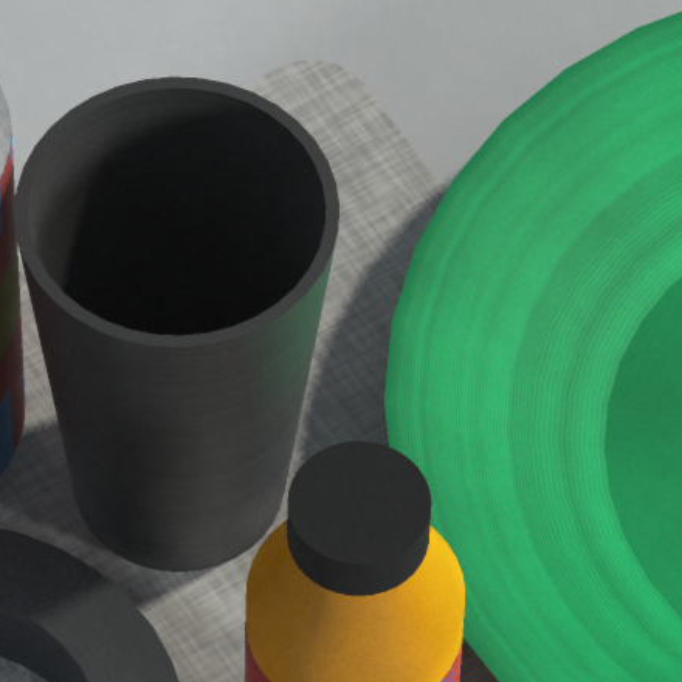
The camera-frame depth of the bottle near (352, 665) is 1.2 m.
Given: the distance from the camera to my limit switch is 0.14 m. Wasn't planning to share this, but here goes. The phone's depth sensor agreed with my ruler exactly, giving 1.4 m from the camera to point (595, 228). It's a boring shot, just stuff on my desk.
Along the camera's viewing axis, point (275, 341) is 1.3 m out.
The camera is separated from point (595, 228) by 1.4 m.
